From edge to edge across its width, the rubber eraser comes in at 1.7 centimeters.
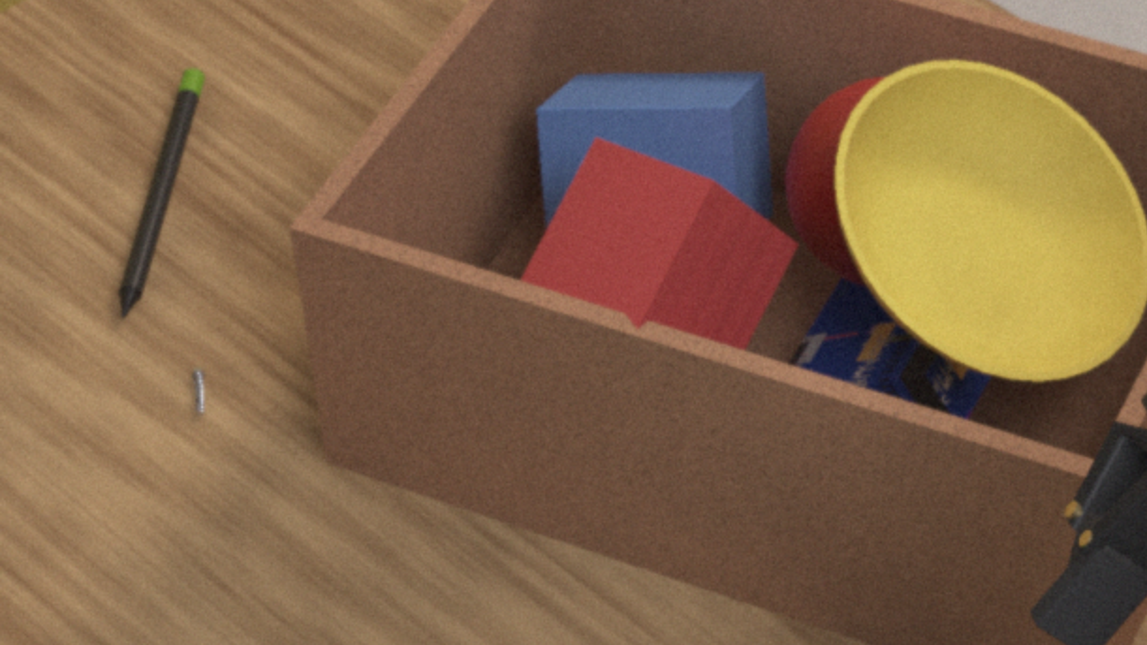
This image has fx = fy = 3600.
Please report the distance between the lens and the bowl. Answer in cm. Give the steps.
Real size ≈ 12.3 cm
Edge pixels: (865, 95), (1118, 348)
Size in the image = √((1118 − 865)² + (348 − 95)²) = 358 px
Depth = focal length × real size / size in the image = 3600 × 12.3 / 358 = 123.7 cm
